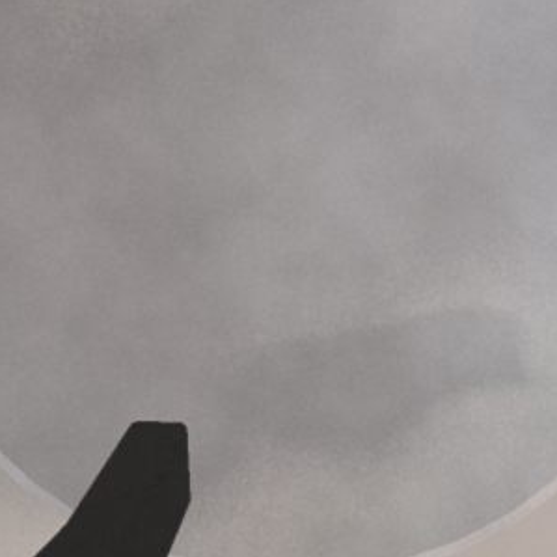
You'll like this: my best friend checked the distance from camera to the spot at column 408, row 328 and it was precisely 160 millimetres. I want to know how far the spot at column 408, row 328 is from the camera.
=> 160 millimetres.
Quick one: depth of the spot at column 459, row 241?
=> 153 millimetres.
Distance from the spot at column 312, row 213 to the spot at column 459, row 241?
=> Straight line: 30 millimetres.
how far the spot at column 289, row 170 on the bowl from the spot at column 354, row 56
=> I get 26 millimetres.
